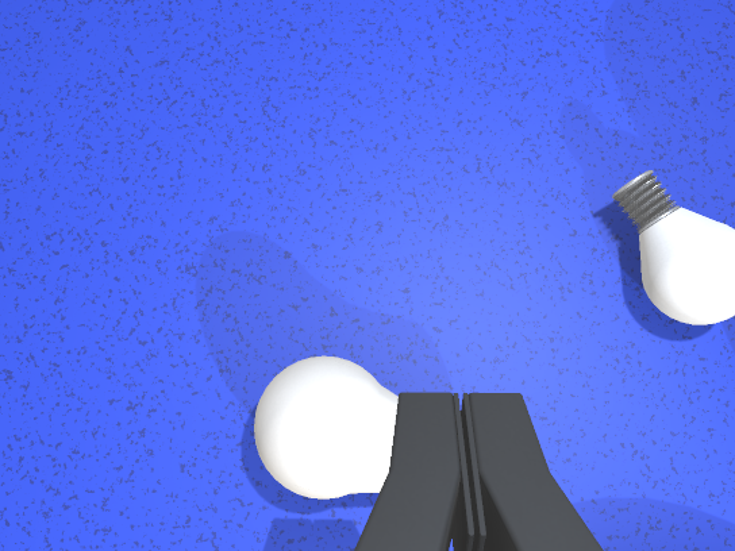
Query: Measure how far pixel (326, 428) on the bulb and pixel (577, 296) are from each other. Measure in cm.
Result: 11.3 cm
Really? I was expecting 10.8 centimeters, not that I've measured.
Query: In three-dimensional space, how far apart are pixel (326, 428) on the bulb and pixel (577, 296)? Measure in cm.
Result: 11.3 cm
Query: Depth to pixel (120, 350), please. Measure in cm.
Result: 25.4 cm
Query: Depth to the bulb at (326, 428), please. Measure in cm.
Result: 20.6 cm
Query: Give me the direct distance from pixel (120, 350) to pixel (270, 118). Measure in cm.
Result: 10.6 cm
